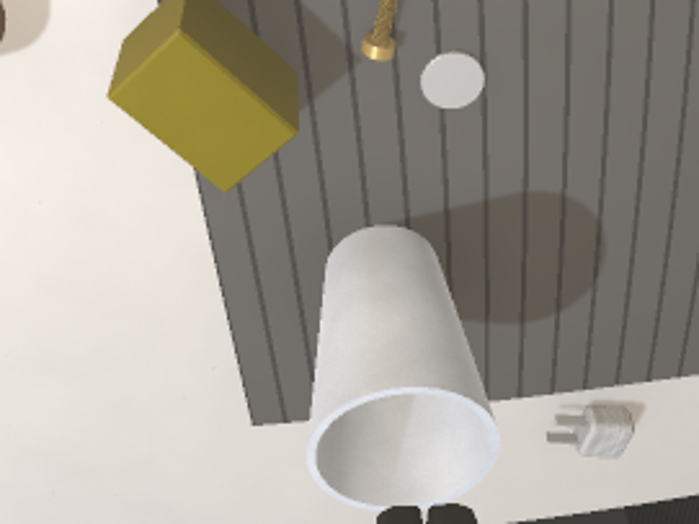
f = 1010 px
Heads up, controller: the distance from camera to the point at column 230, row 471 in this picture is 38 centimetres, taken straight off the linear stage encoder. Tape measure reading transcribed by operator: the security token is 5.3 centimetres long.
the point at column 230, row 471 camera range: 38 centimetres
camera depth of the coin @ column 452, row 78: 27.4 centimetres
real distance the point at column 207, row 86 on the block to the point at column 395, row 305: 7.9 centimetres
